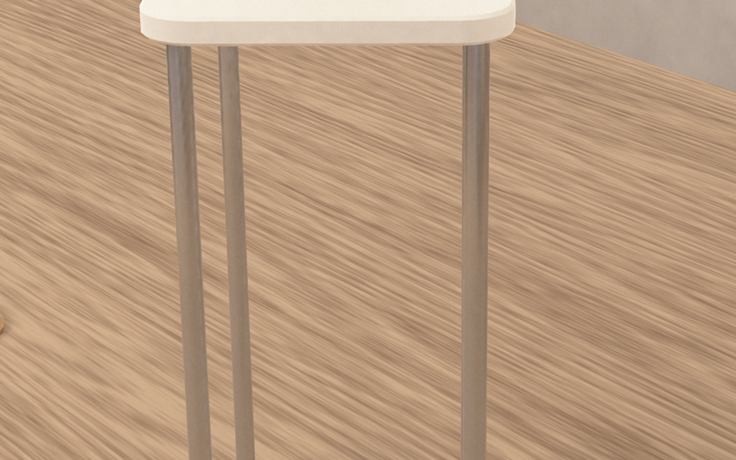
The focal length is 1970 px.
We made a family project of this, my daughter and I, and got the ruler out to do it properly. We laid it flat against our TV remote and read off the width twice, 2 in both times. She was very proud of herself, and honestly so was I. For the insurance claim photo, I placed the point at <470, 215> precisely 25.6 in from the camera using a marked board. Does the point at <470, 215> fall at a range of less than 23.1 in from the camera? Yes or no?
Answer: No
